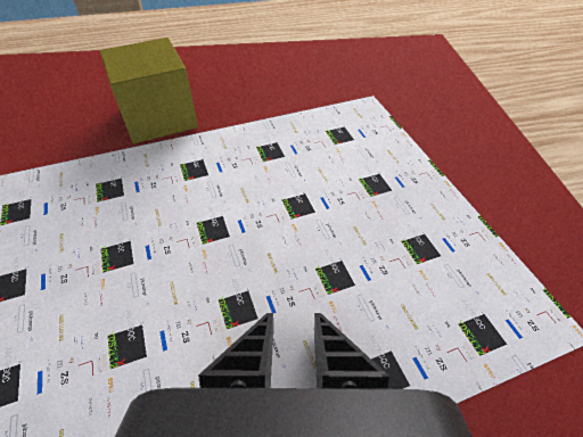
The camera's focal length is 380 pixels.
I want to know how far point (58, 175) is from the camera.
9.4 inches
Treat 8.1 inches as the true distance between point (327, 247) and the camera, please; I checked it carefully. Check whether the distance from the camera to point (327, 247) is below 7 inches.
no
